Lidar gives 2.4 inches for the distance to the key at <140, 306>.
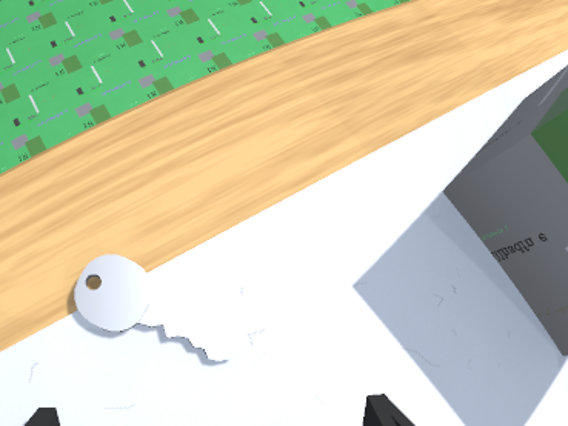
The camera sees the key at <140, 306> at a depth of 2.4 inches.
